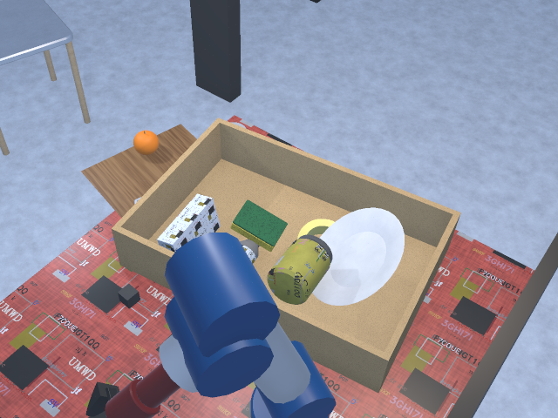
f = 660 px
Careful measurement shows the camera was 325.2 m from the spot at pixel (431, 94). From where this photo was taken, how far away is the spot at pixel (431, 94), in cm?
Roughly 325.2 cm. The 325.2 m figure must have the wrong number or unit.

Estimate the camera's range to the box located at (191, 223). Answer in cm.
Approximately 137.9 cm.

